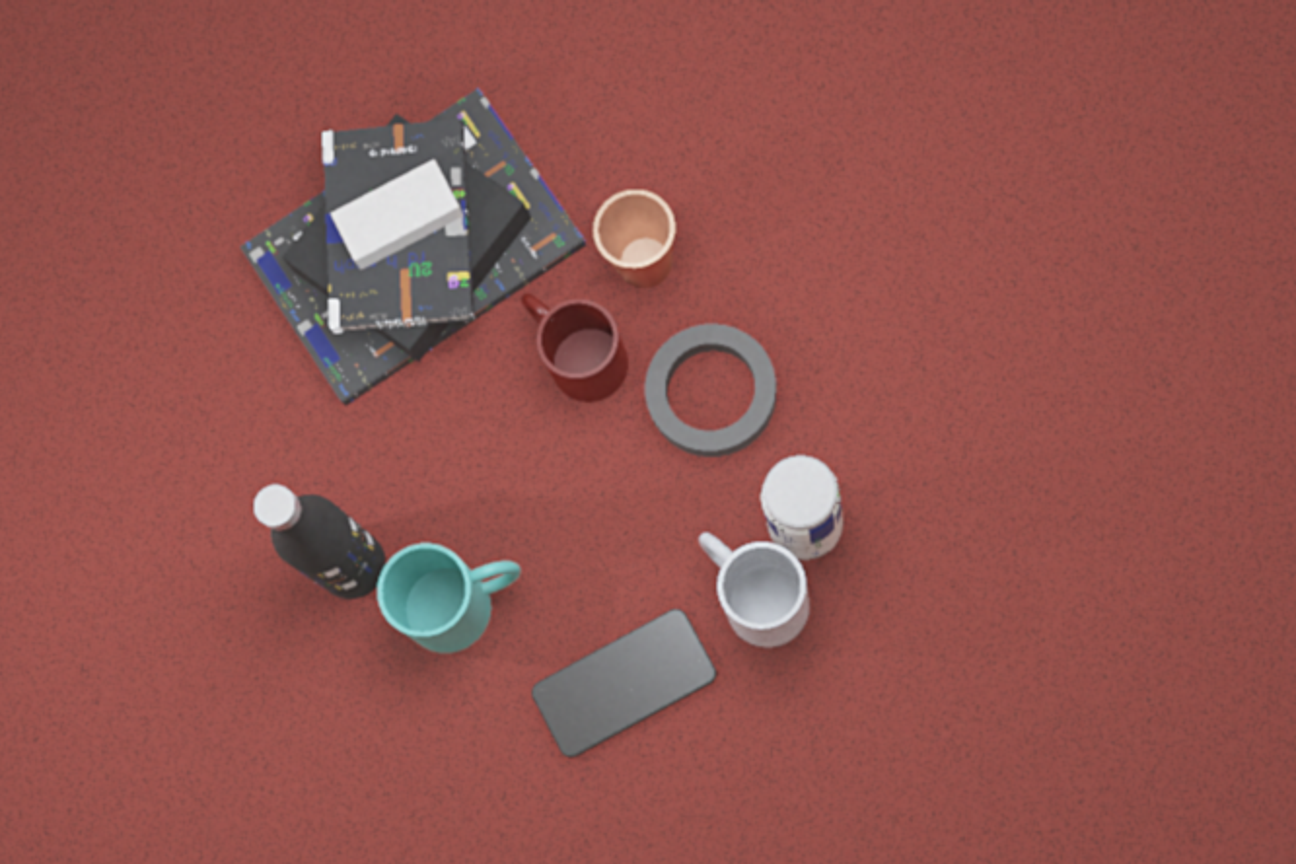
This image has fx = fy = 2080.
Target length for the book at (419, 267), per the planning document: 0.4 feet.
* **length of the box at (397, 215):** 0.3 feet
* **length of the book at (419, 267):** 0.6 feet
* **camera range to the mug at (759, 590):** 5.7 feet
